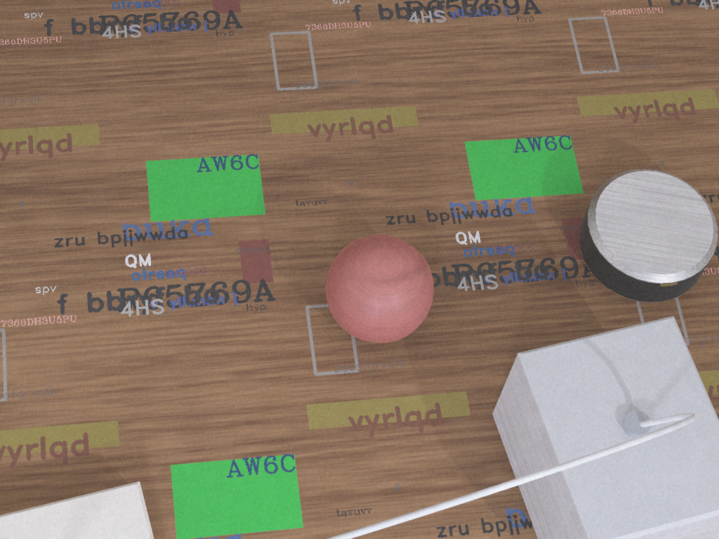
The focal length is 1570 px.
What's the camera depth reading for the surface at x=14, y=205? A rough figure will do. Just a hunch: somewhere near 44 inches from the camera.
40 inches
